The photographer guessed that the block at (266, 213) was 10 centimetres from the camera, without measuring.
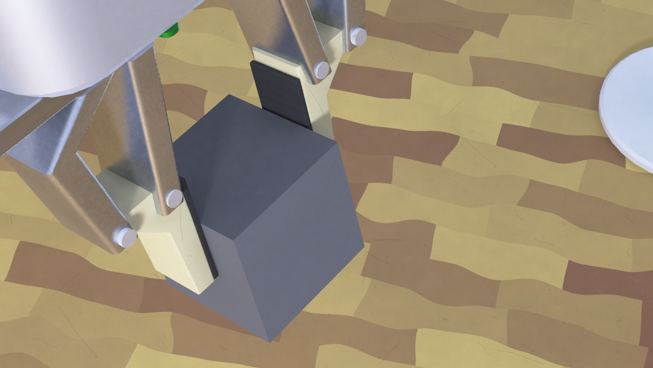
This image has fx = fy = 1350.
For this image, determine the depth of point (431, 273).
75.7 centimetres.

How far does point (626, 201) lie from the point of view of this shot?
79 centimetres.

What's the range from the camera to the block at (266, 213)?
32.9 centimetres.

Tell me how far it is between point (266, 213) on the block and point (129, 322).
42.4 centimetres.

